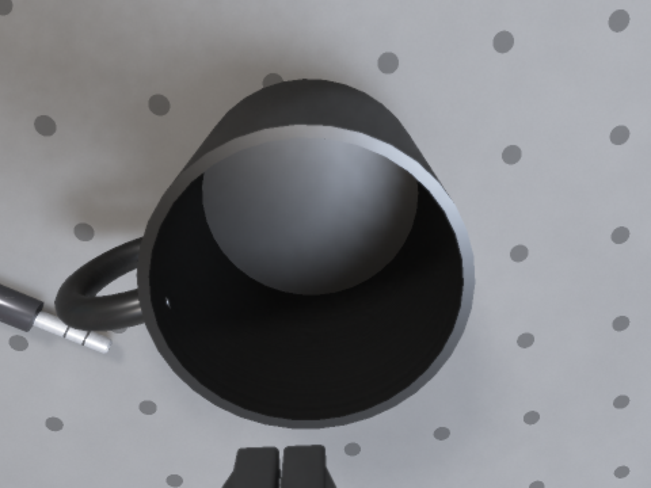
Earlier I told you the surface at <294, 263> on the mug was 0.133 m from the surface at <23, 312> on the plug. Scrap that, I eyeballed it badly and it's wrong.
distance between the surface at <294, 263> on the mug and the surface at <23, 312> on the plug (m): 0.104
